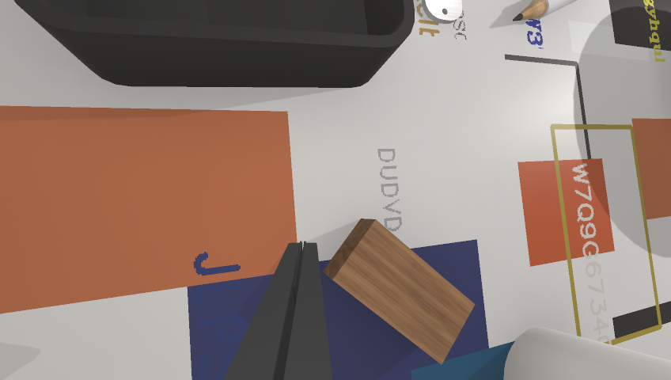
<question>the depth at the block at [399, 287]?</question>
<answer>13.5 cm</answer>
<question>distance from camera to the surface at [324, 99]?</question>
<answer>15.3 cm</answer>
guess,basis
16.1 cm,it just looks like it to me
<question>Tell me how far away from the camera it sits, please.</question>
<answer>15.3 cm</answer>
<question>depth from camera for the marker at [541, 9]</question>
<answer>19 cm</answer>
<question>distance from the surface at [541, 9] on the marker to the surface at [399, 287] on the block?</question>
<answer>20.9 cm</answer>
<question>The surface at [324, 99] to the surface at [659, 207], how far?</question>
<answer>28.6 cm</answer>
